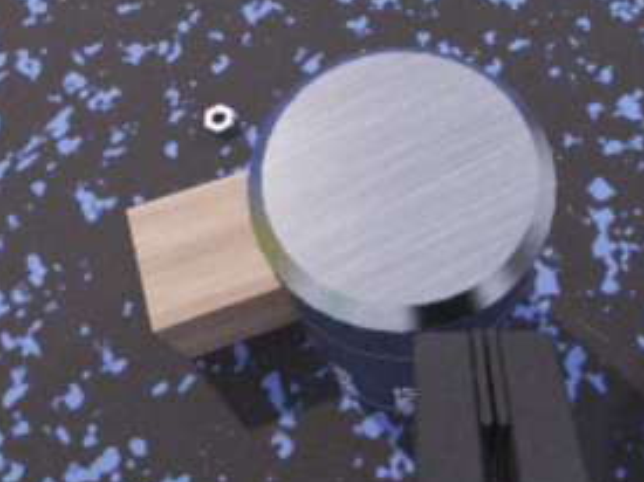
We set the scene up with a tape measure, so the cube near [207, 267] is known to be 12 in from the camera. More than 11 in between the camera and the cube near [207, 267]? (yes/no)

Yes

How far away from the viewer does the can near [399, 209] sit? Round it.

8 in

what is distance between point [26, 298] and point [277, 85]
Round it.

6 in

